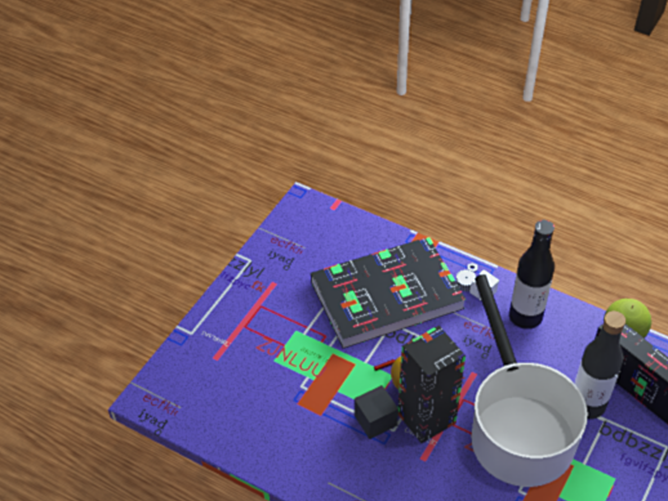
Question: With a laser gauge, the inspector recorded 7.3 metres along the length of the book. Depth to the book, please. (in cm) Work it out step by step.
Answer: 7.3 metres can't be right, so I'll go by the picture.
Real size ≈ 23.0 cm
Endpoints: (325, 310), (448, 271)
Apparent size = √((448 − 325)² + (310 − 271)²) = 129 px
Focal length ≈ 1070 px
Depth = focal length × real size ÷ apparent size = 1070 × 23.0 ÷ 129 = 190.8 cm
